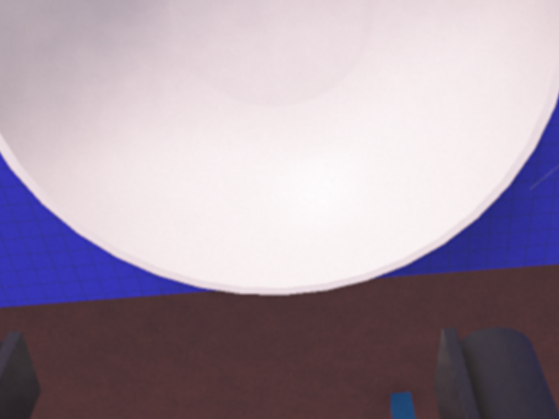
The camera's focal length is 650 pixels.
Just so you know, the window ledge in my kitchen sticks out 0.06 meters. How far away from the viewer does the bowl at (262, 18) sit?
0.209 meters
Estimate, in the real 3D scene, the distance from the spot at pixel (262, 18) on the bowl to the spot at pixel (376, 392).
1.375 meters
